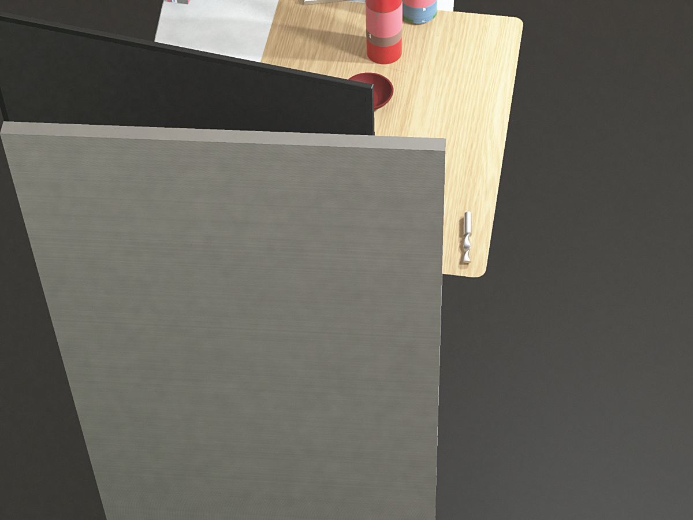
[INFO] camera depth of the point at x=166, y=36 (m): 2.78
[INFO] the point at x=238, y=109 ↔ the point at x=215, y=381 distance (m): 0.41
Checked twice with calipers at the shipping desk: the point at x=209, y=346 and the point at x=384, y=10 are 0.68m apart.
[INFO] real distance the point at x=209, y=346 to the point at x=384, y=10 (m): 0.68
